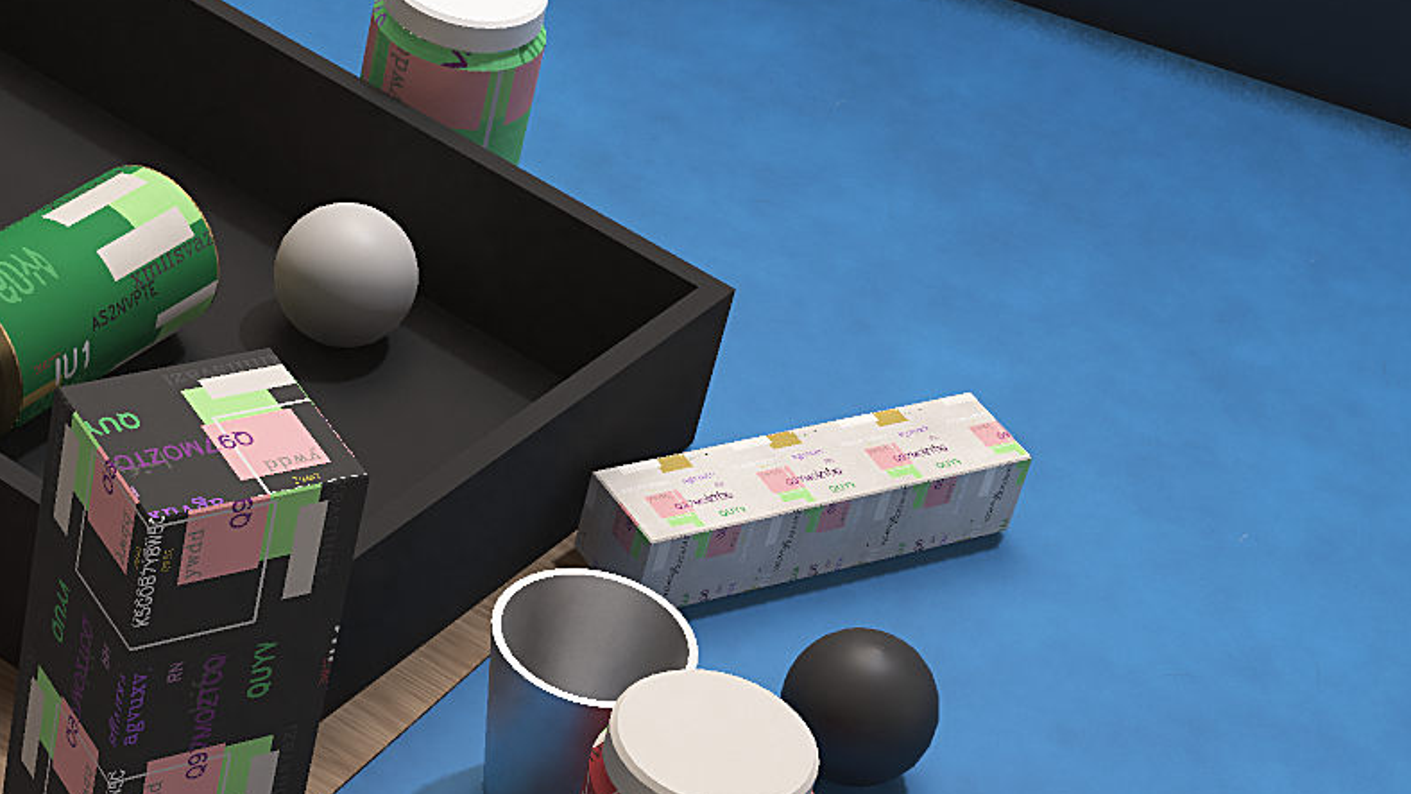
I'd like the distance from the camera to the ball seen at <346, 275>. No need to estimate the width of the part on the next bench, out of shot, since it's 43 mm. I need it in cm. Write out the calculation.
Physical size ≈ 5.6 cm
Endpoints: (274, 275), (418, 275)
Size in the image = 418 - 274 = 144 px
Focal length ≈ 3620 px
Distance from the camera = focal length * physical size / size in the image = 3620 * 5.6 / 144 = 140.8 cm
